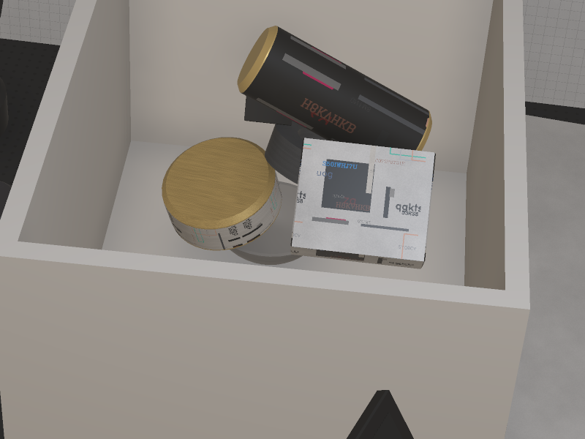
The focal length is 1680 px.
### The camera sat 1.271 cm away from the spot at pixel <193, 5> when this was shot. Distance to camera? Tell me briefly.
It looks closer to 1.271 metres, so I'd double-check that 1.271 cm.

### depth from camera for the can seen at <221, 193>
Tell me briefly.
1.215 metres from the camera.

